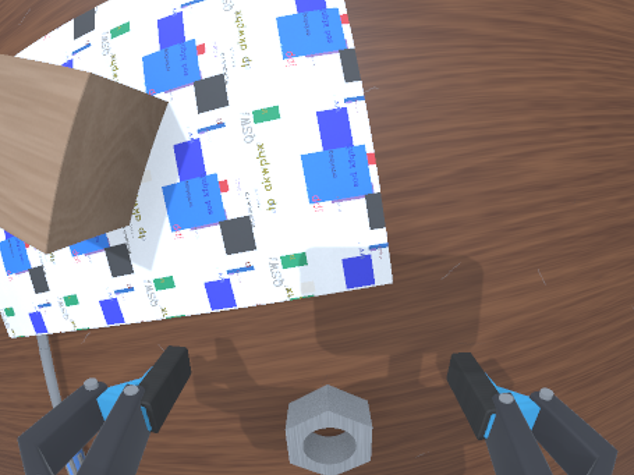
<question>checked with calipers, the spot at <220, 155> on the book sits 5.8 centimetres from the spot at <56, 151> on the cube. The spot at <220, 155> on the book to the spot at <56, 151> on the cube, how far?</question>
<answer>5.8 centimetres</answer>
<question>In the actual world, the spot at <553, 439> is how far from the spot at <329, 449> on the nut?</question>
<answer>about 11.3 centimetres</answer>
